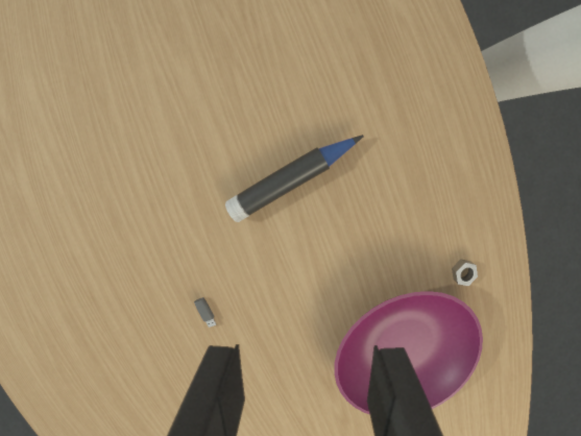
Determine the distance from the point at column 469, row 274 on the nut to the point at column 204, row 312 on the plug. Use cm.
22.7
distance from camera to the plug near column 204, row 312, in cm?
26.8
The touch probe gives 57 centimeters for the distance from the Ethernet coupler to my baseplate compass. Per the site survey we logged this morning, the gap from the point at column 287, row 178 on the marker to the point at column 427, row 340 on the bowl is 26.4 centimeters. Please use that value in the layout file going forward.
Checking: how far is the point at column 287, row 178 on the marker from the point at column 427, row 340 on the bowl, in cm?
26.4
